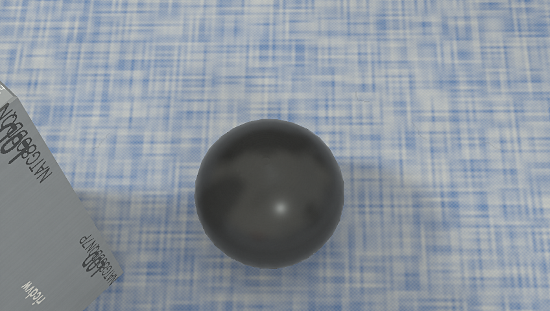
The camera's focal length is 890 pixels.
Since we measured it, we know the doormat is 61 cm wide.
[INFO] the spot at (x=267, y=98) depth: 45.7 cm
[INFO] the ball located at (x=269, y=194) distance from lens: 36.4 cm
